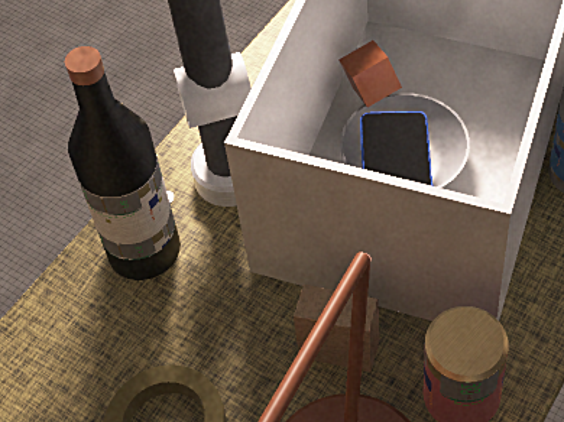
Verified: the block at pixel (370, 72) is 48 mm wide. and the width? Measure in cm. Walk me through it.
True size = 4.8 cm (as stated)
So the width is 4.8 cm.
